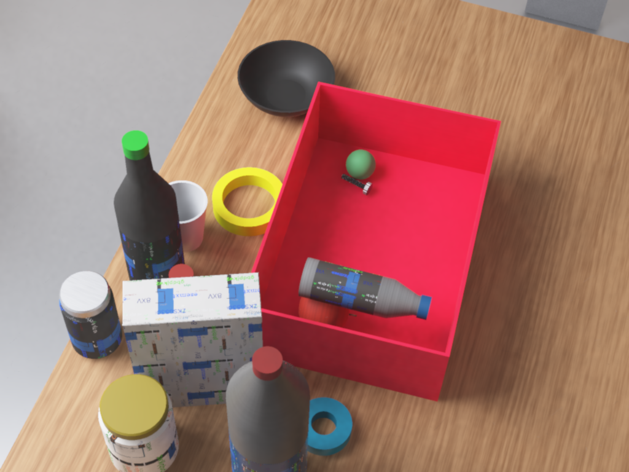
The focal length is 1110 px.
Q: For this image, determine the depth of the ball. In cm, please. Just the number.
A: 158
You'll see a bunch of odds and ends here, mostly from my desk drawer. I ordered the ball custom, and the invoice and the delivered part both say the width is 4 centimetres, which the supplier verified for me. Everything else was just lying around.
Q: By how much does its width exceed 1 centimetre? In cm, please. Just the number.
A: 3
